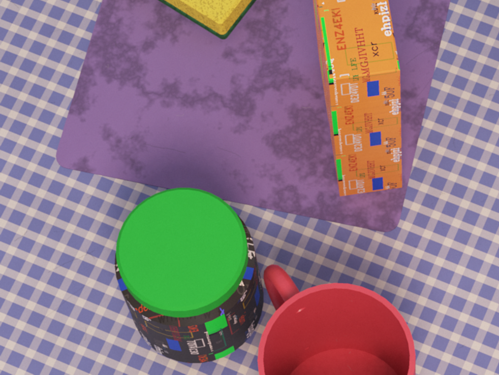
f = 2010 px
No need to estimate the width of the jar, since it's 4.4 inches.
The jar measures 4.4 inches across.
